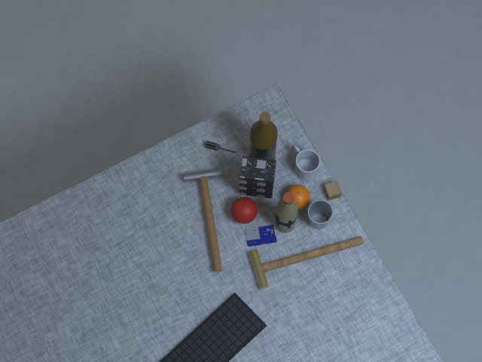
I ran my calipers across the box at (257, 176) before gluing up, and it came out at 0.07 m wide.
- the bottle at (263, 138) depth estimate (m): 2.83
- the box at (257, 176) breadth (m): 0.07
